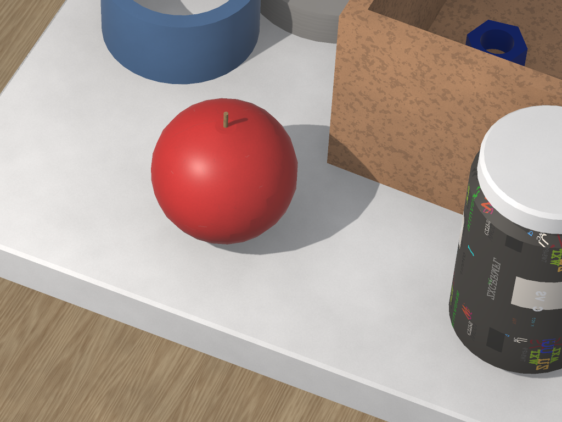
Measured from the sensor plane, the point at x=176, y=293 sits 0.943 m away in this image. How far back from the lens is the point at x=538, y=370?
0.915 m
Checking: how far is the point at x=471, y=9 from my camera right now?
1.056 m
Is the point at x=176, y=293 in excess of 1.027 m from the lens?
no
